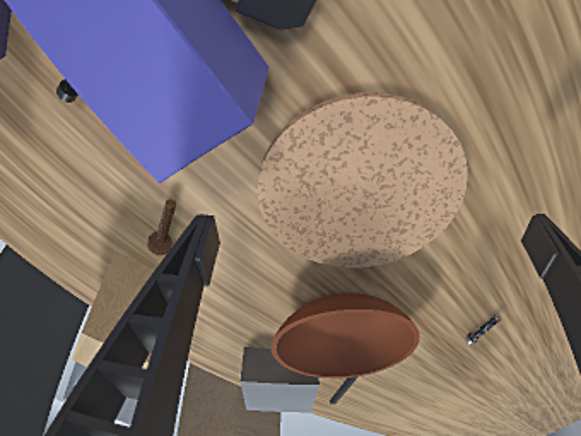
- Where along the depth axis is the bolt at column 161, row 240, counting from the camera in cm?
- 16.4 centimetres
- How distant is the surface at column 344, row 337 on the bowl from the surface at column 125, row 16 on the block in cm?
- 21 centimetres
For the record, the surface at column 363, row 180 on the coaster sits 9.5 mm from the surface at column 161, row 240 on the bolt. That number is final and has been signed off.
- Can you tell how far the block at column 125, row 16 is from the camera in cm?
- 6.6 centimetres
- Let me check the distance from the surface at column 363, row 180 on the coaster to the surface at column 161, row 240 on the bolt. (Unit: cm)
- About 9.5 centimetres, going by the photo. Is 9.5 mm a typo?
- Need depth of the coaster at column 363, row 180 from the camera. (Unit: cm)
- 14.3 centimetres
